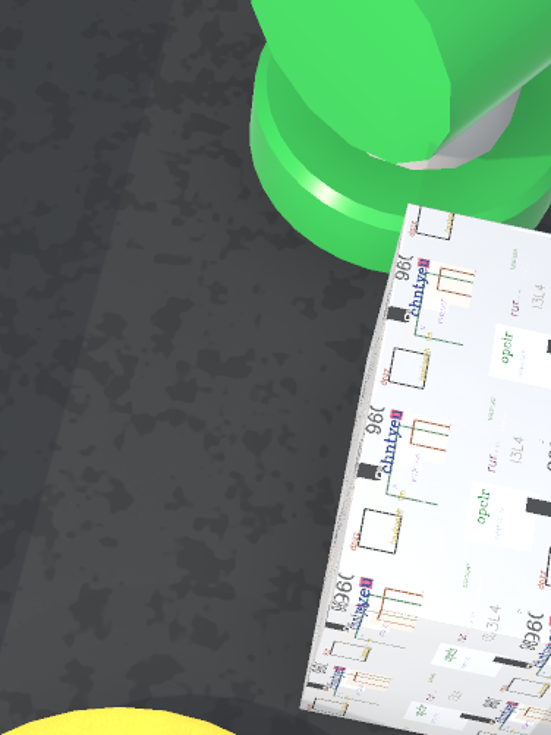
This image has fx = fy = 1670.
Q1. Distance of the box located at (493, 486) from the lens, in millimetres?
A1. 465

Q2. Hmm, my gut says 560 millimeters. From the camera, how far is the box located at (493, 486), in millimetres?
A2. 465

